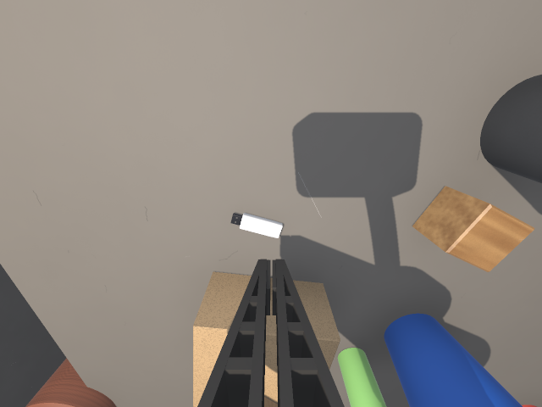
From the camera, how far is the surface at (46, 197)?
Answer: It's about 6 in away.
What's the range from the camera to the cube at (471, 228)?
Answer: 4.8 in from the camera.
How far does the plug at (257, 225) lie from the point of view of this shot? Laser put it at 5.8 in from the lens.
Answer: The depth is 5.8 in.
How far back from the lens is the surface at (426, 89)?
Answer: 4.8 in from the camera.
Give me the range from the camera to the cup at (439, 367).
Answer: Depth: 5.7 in.
